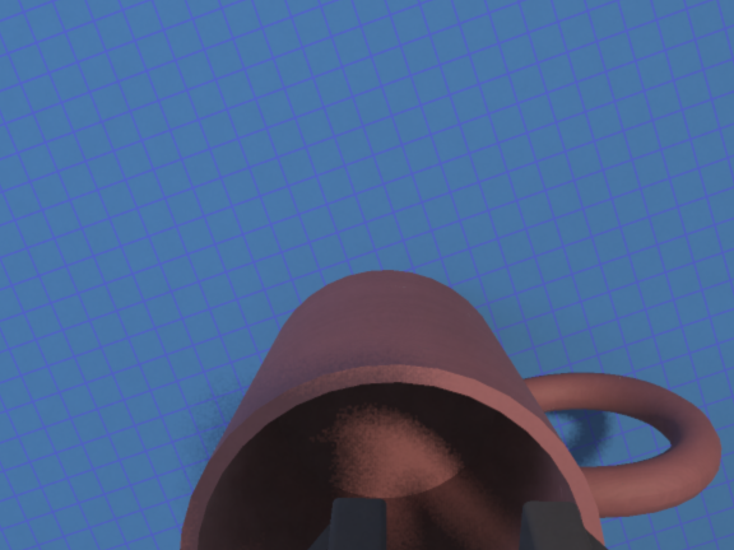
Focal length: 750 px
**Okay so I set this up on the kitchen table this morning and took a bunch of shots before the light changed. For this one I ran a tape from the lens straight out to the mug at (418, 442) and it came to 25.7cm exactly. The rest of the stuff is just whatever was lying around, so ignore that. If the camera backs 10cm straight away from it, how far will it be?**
35.7cm

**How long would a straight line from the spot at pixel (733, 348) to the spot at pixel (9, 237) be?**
about 24.7cm

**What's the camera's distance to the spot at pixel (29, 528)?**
about 26.9cm

